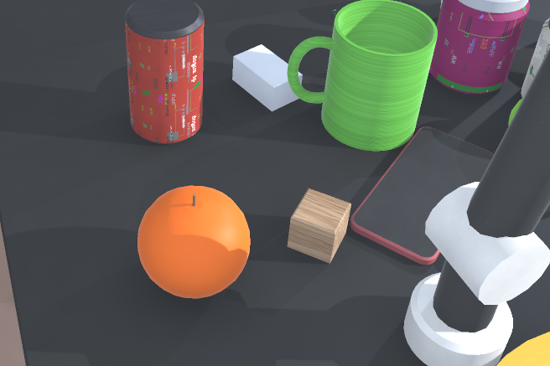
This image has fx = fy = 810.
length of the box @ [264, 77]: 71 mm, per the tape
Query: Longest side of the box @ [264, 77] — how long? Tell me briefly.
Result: 71 mm, going by the figure you gave.
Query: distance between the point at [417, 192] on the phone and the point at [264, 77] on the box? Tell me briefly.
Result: Straight line: 182 mm.
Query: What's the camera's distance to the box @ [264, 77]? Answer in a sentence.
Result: It's 773 mm away.
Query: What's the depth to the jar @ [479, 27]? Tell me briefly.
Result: Depth: 755 mm.
